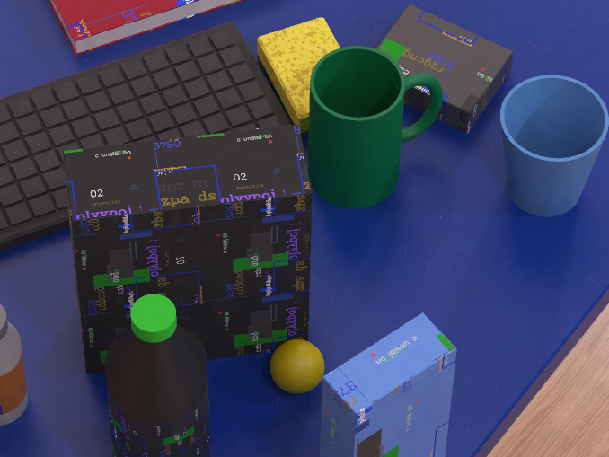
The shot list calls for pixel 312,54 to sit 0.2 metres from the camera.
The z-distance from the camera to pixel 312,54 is 2.1 metres.
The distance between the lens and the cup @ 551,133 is 2.1 metres.
